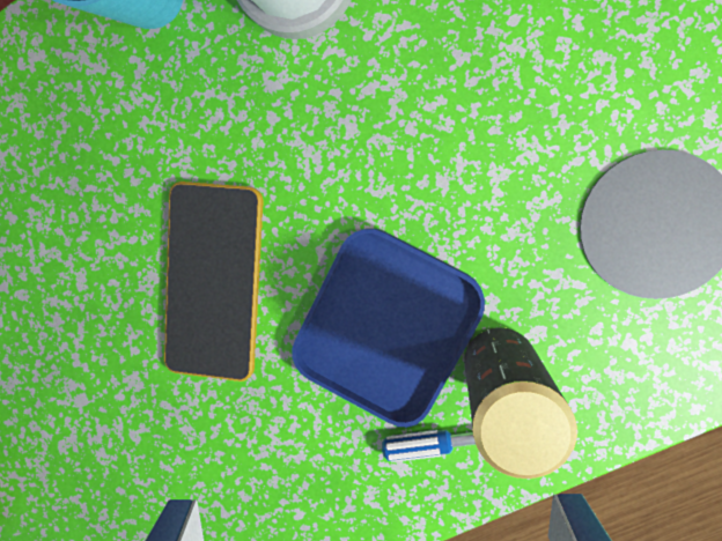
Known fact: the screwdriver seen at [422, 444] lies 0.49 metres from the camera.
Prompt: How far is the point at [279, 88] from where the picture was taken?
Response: 0.49 metres

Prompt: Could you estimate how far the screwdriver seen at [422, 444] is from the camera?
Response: 0.49 metres

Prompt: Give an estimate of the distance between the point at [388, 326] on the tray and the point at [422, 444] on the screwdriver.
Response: 0.11 metres

